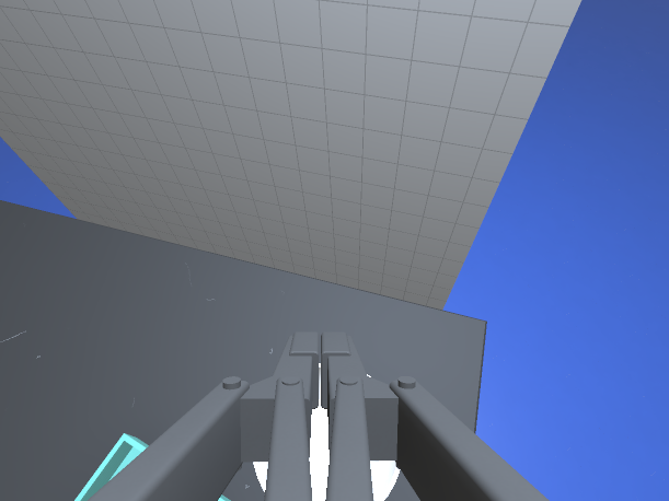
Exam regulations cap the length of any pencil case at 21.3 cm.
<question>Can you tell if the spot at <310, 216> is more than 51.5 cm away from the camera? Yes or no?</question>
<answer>Yes</answer>
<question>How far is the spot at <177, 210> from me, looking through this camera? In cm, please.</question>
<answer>About 86.5 cm from the camera.</answer>
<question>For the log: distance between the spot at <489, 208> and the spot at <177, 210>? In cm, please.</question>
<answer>It comes to 113.1 cm.</answer>
